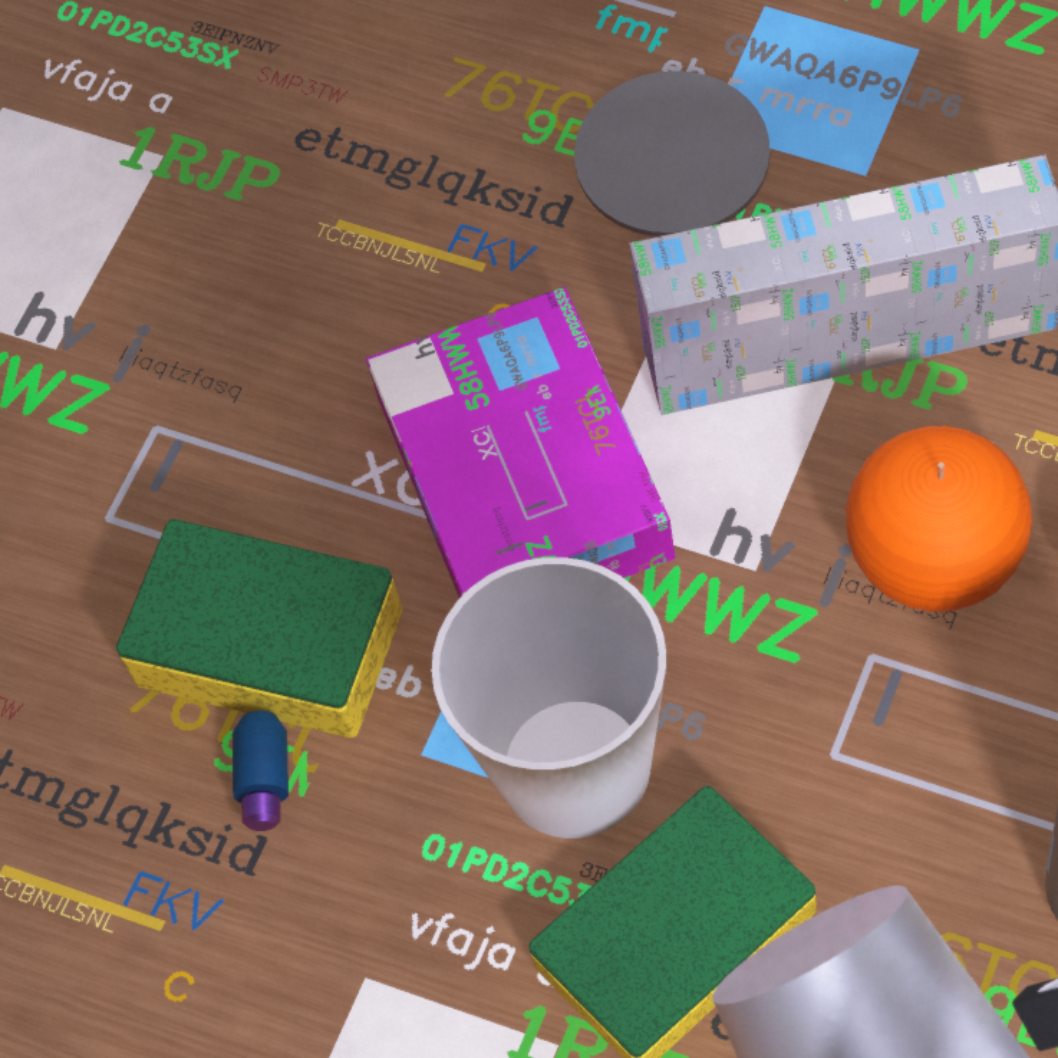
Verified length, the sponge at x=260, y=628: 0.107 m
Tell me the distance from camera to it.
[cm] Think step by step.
Actual size = 10.7 cm (given)
Opposite edges: (137, 597), (385, 657)
Apparent size = sqrt((385 - 137)^2 + (657 - 597)^2) = 255 px
Focal length ≈ 2770 px
Depth = focal length * actual size / apparent size = 2770 * 10.7 / 255 = 116.2 cm
